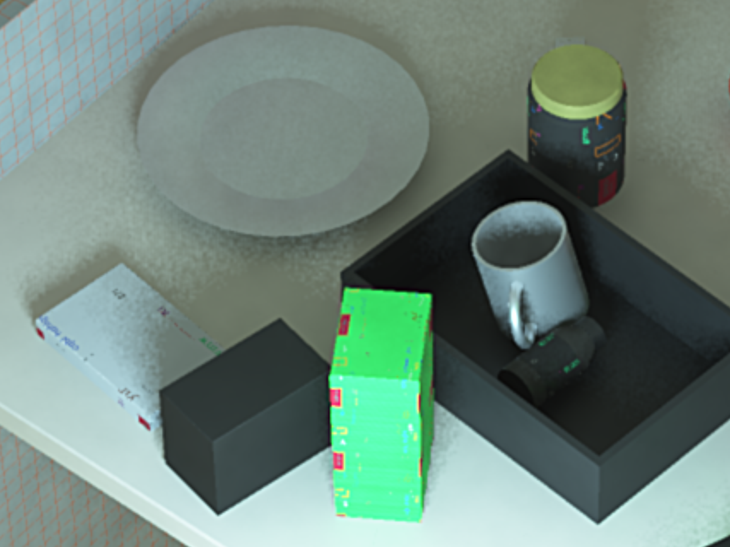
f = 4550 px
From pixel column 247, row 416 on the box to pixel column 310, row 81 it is 48 centimeters.
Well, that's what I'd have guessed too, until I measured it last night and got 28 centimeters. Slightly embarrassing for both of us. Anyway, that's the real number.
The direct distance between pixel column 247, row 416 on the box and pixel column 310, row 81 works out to 28 centimeters.
